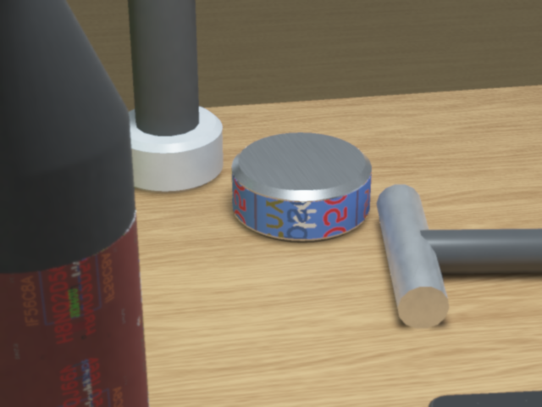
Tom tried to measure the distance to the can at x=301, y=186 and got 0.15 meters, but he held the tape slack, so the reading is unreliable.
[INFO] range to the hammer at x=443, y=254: 0.63 meters
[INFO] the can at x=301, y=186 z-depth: 0.663 meters
